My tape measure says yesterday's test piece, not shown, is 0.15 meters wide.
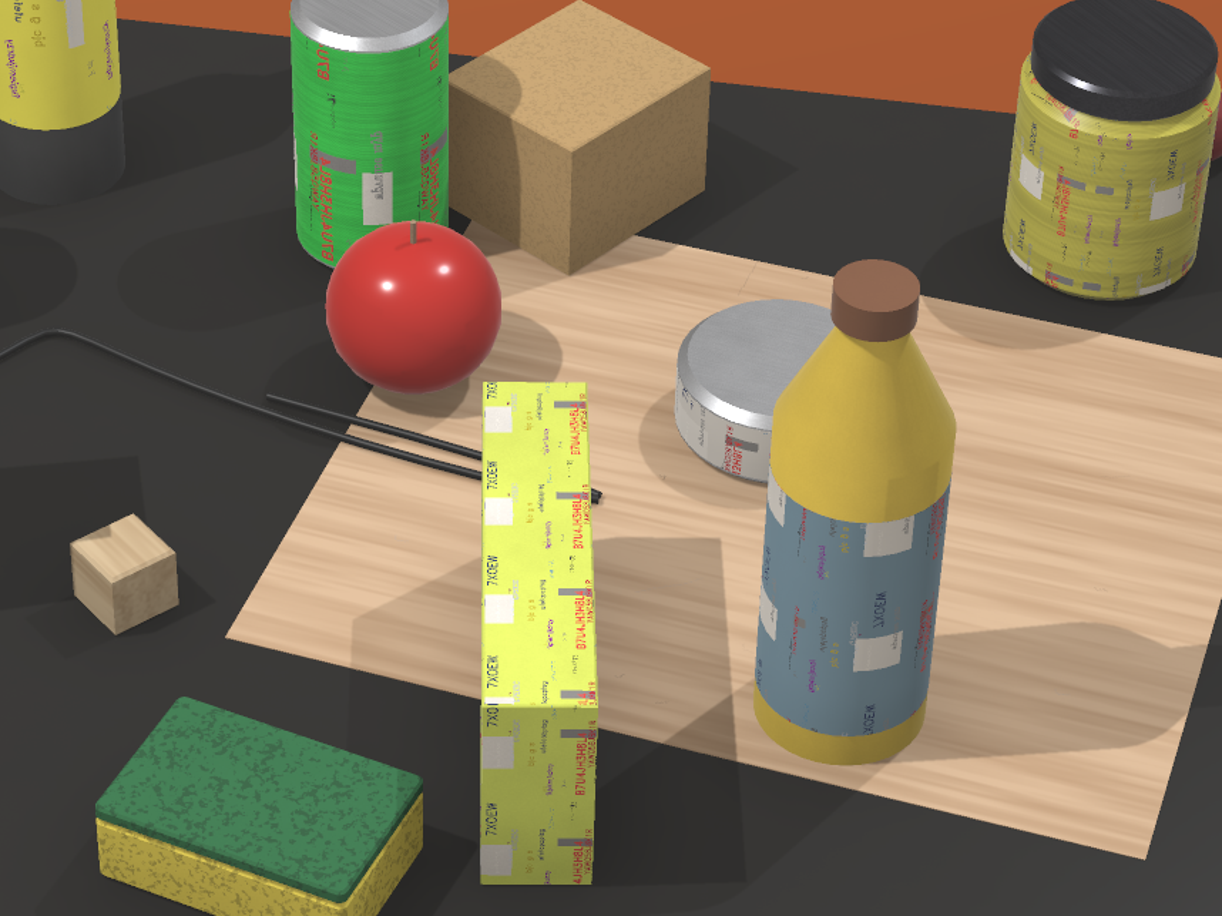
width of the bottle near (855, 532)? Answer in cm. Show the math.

Distance from the camera: about 135.3 cm
Endpoints: (767, 505), (946, 519)
Apparent span = sqrt((946 - 767)^2 + (519 - 505)^2) = 180 px
Focal length: about 3810 px
Real span = distance from the camera * apparent span / focal length = 135.3 * 180 / 3810 = 6.4 cm
